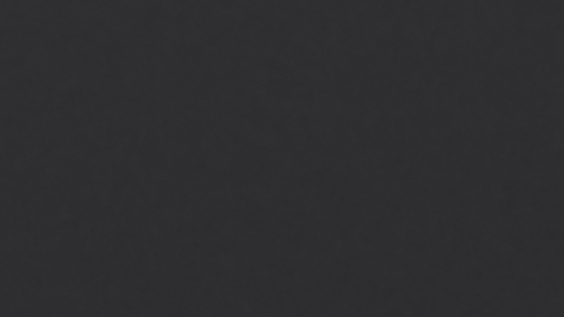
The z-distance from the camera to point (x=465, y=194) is 1.79 m.
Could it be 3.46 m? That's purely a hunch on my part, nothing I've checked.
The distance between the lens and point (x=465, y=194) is 1.79 m.
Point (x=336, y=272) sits 1.78 m from the camera.
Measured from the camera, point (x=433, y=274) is 1.81 m away.
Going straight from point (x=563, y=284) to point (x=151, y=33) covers 0.35 m.
